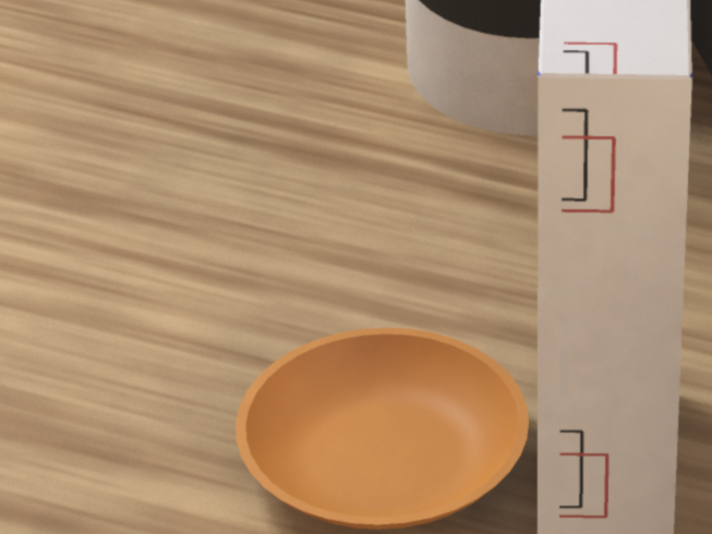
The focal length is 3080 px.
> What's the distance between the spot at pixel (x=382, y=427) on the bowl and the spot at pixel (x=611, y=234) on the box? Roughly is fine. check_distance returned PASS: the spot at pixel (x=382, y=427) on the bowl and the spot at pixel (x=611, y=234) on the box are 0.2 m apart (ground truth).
0.2 m.
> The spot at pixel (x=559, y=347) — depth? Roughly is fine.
1.05 m.
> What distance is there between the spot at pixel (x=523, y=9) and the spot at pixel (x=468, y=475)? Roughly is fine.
0.23 m.
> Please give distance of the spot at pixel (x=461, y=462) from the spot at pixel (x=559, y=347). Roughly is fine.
0.13 m.
